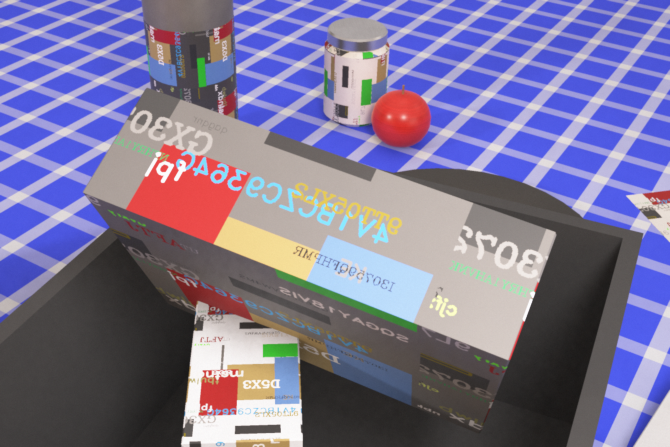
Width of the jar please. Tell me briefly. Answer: Around 71 mm across.
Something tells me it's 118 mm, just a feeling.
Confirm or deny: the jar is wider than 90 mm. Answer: no
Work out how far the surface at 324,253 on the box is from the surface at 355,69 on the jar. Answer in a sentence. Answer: That's roughly 599 mm.
